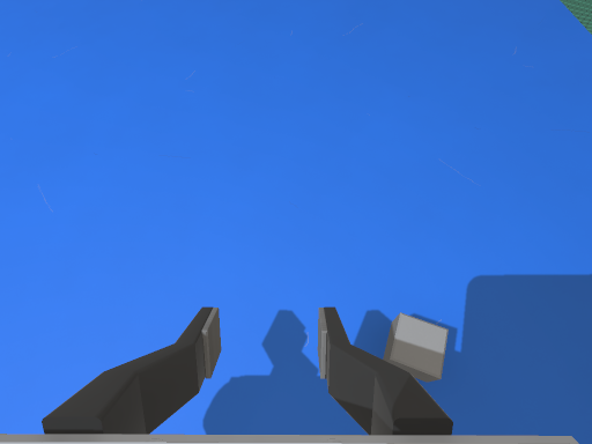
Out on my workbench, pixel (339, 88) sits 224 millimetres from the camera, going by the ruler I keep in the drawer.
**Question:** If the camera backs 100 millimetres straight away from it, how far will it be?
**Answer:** 324 millimetres

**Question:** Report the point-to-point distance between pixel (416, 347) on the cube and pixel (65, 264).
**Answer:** About 175 millimetres

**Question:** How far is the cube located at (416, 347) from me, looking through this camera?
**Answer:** About 118 millimetres

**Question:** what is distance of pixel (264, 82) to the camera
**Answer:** About 232 millimetres

